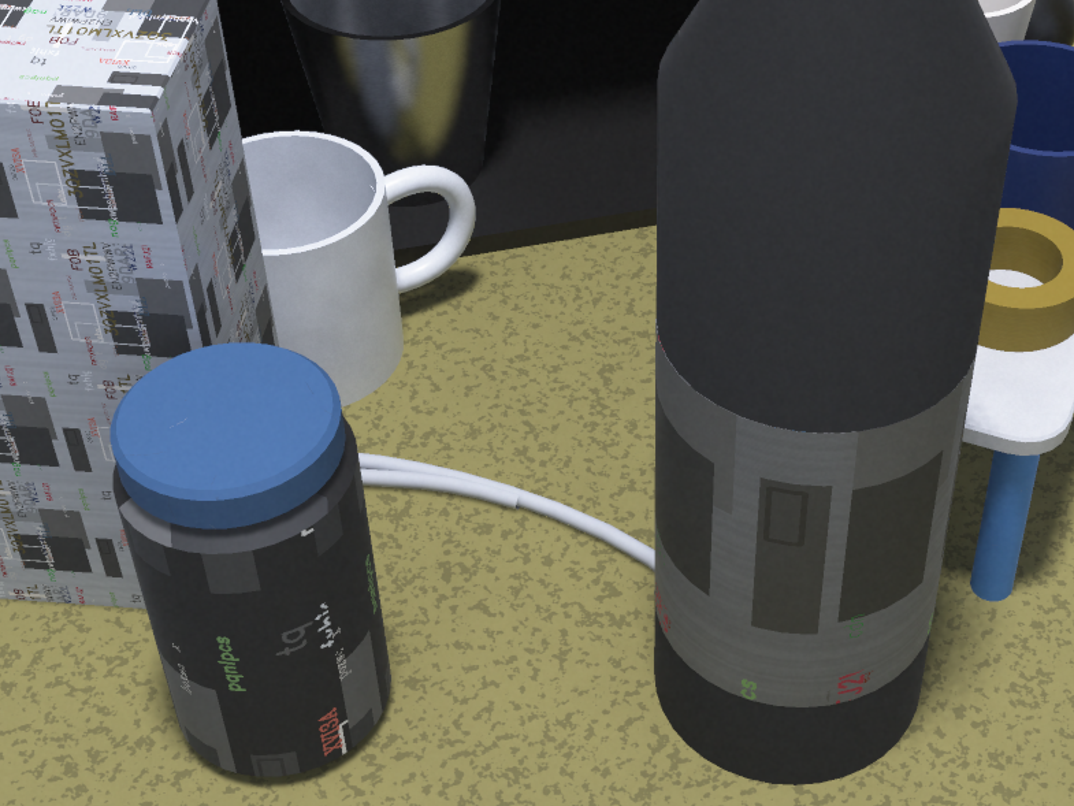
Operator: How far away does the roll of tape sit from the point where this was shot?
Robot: 627 mm
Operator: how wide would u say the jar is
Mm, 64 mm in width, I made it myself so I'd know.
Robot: 64 mm
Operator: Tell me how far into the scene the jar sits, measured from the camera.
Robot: 500 mm
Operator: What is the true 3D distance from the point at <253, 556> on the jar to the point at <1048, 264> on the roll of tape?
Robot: 282 mm
